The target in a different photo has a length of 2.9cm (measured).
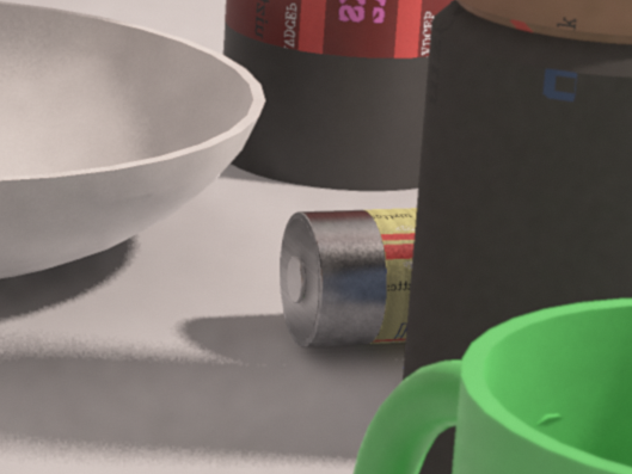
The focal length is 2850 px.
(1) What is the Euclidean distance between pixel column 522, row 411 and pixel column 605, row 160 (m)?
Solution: 0.106
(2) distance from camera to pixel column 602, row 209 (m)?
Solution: 0.514
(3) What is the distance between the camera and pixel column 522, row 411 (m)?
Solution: 0.415
